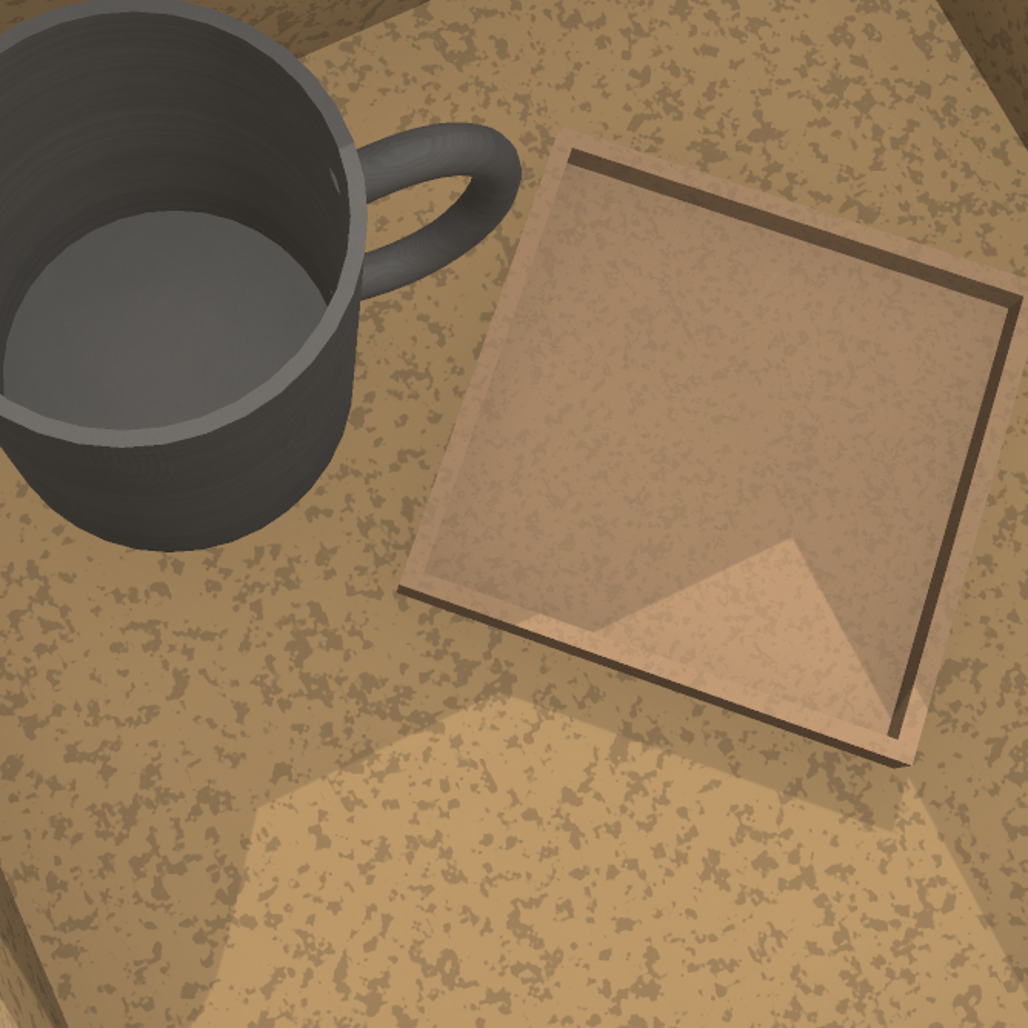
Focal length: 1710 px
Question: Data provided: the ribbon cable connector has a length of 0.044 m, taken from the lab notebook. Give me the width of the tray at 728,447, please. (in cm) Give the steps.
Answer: Distance from the camera ≈ 37.7 cm
Edge pixels: (477, 362), (978, 529)
Size in the image = sqrt((978 - 477)^2 + (529 - 362)^2) = 528 px
True size = distance from the camera * size in the image / focal length = 37.7 * 528 / 1710 = 11.6 cm
